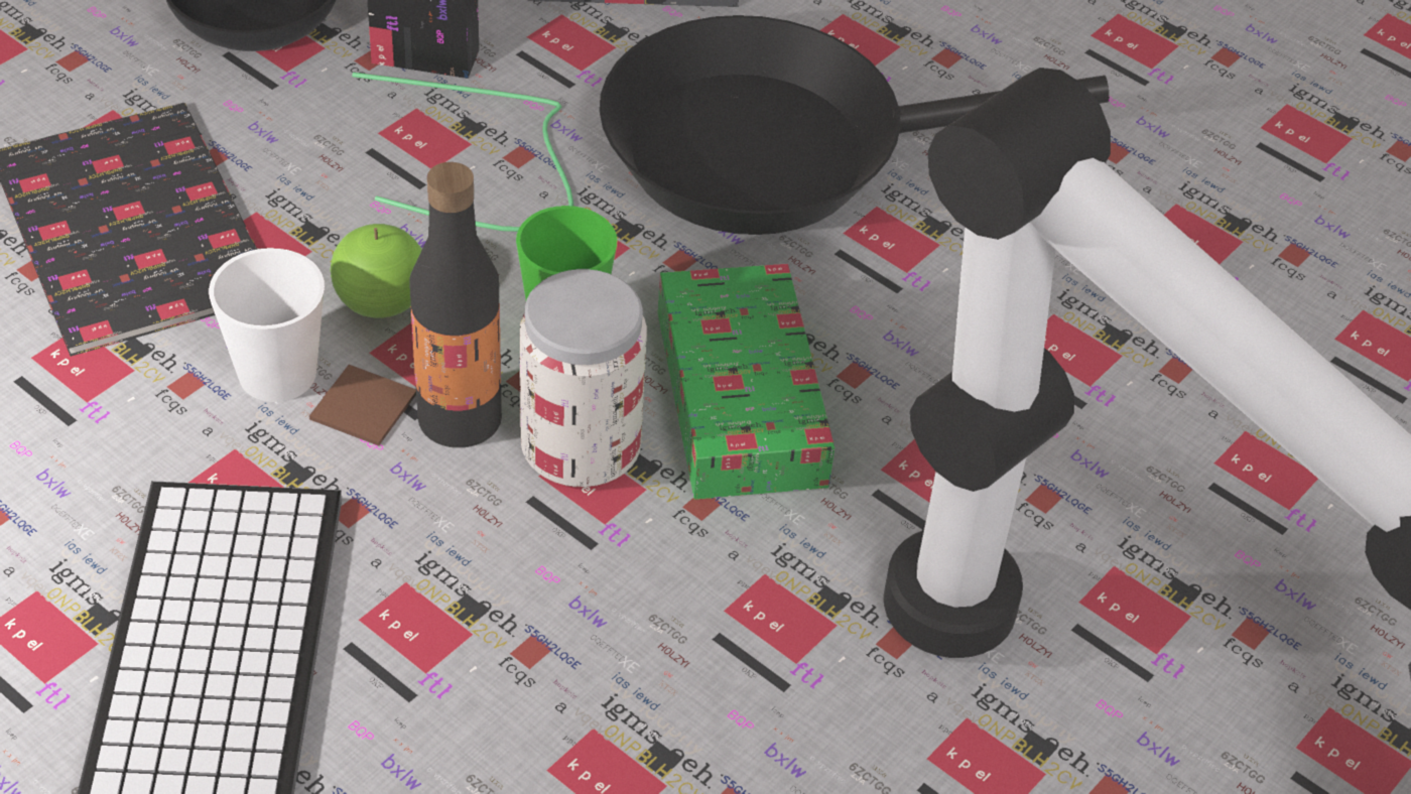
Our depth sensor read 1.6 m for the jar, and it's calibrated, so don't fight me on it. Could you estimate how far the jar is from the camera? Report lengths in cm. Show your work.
Depth ≈ 160.0 cm (from the question)
There's nothing to calculate: the depth is 160.0 cm.
